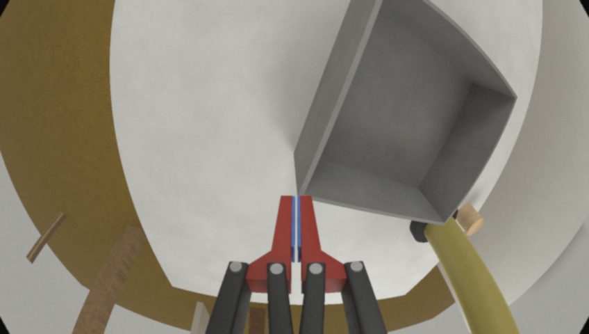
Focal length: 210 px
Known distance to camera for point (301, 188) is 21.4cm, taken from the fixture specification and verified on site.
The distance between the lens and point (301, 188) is 21.4cm.
